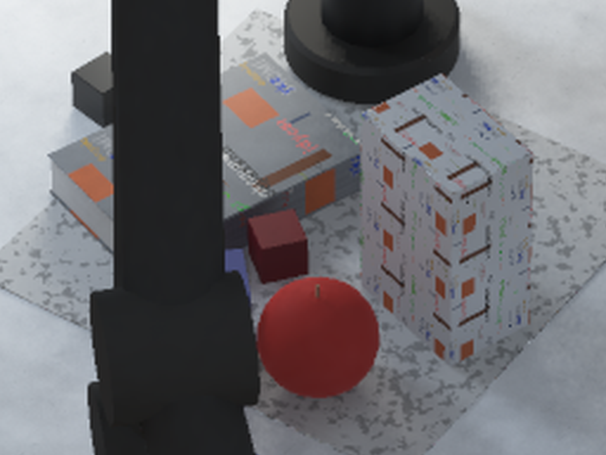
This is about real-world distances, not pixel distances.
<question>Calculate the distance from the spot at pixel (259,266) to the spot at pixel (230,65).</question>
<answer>The Euclidean distance from the spot at pixel (259,266) to the spot at pixel (230,65) measures 23 centimetres.</answer>
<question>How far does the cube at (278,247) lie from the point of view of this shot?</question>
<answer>The distance between the lens and the cube at (278,247) is 372 centimetres.</answer>
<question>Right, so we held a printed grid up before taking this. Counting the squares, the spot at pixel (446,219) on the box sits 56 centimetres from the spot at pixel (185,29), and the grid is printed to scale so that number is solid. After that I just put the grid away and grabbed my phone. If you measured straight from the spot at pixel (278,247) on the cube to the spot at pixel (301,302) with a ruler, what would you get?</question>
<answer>A string stretched from the spot at pixel (278,247) on the cube to the spot at pixel (301,302) would measure 10 centimetres.</answer>
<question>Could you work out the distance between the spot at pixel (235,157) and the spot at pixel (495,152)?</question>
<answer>The direct distance between the spot at pixel (235,157) and the spot at pixel (495,152) works out to 23 centimetres.</answer>
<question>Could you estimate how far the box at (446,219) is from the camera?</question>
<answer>Measured from the camera, the box at (446,219) is 327 centimetres away.</answer>
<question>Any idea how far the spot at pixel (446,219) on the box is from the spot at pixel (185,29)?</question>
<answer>Measured in 3D, the distance from the spot at pixel (446,219) on the box to the spot at pixel (185,29) is 56 centimetres.</answer>
